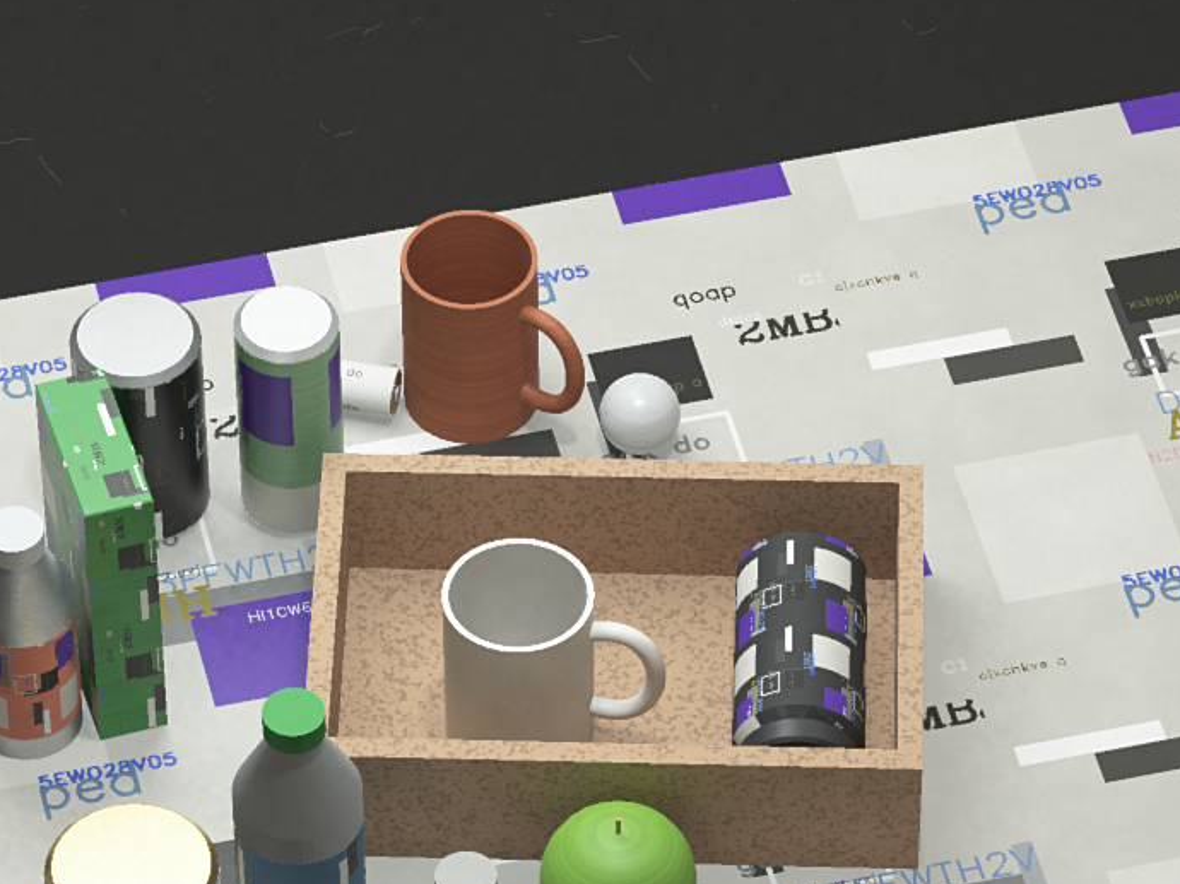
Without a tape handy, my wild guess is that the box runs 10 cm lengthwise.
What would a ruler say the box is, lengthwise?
About 19 cm.
